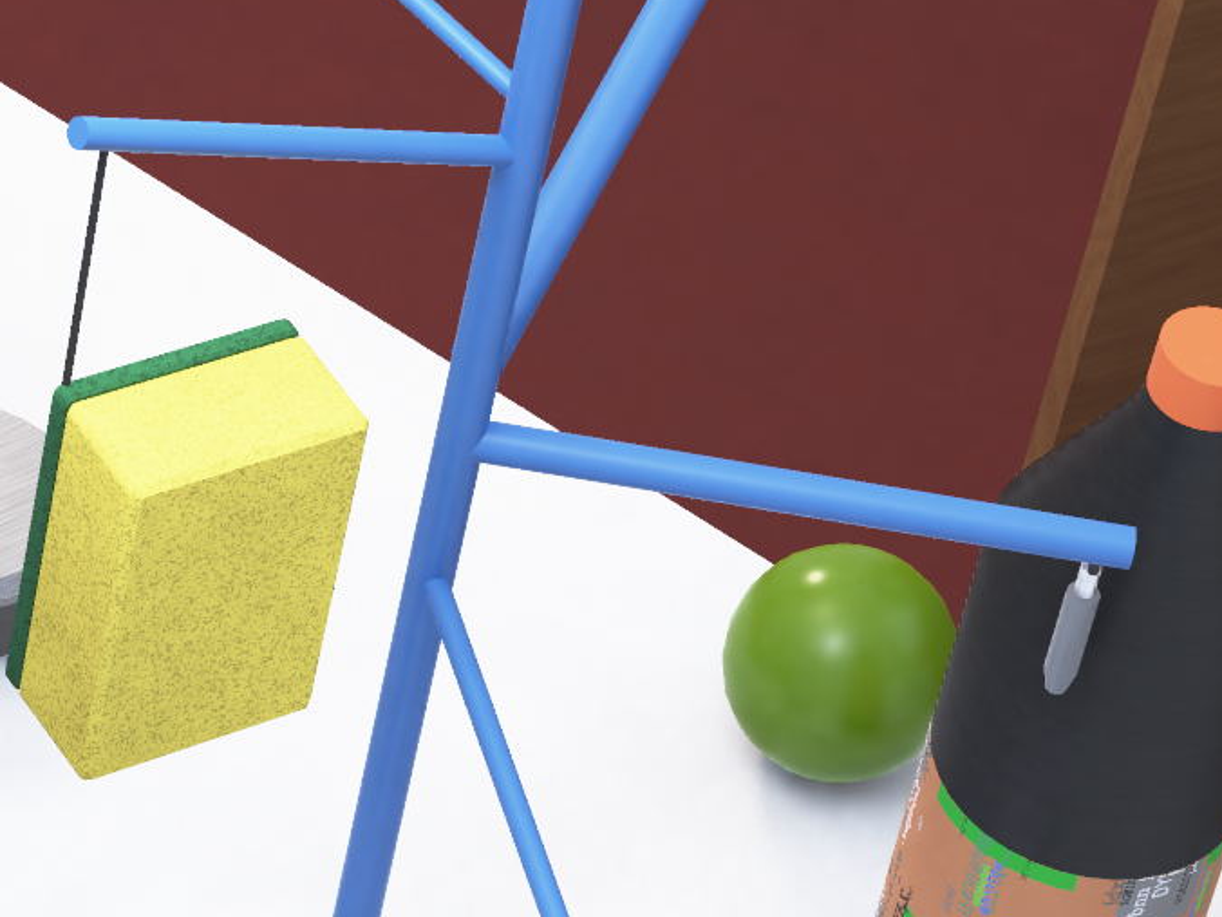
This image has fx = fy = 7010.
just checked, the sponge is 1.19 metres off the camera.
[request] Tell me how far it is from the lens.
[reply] 1.19 metres.
